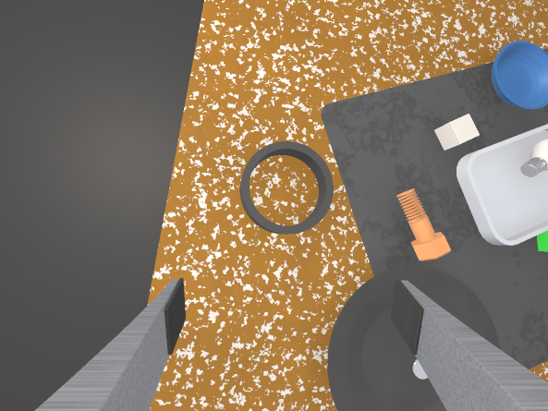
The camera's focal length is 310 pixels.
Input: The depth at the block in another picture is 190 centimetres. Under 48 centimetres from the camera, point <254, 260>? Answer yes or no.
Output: yes
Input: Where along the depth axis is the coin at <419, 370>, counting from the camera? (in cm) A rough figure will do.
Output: 32 centimetres
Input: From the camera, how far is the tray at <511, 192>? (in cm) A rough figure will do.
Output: 37 centimetres
